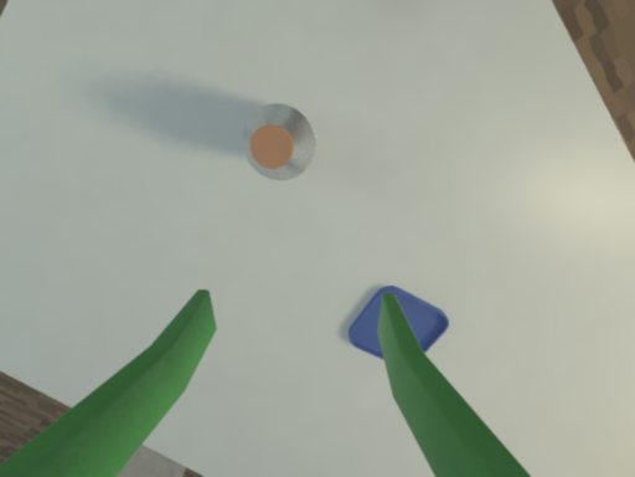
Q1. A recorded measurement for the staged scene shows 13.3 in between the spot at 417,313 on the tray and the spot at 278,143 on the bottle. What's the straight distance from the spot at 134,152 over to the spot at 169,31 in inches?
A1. 5.4 in

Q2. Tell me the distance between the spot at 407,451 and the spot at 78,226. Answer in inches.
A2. 27.3 in

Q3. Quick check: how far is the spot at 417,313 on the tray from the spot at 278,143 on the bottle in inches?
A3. 13.3 in

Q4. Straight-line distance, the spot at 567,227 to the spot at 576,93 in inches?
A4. 6.5 in

